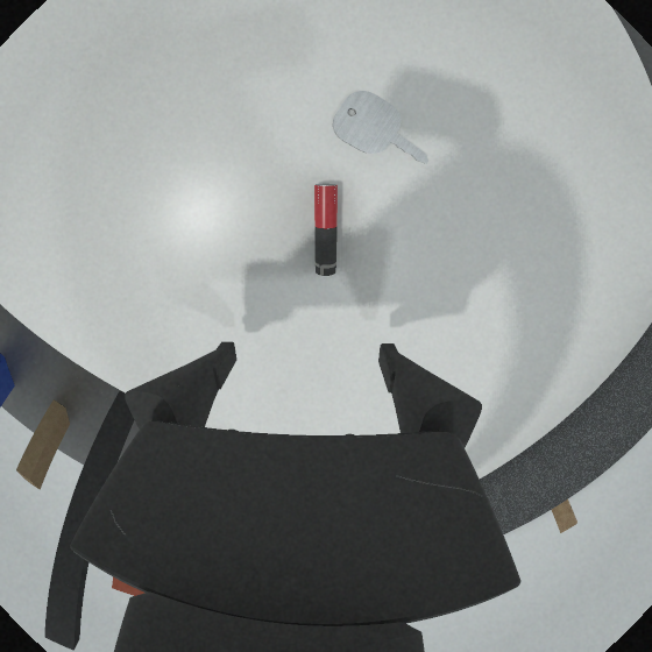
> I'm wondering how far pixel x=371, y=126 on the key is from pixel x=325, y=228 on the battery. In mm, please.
About 53 mm, straight-line.
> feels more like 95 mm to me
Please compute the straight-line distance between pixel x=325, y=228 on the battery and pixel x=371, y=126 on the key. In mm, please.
Around 53 mm, point to point.
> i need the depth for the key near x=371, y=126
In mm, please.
The key near x=371, y=126 sits about 94 mm away.
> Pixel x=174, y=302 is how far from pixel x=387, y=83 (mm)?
Estimated: 163 mm.
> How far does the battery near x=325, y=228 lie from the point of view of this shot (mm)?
I'd say 115 mm.
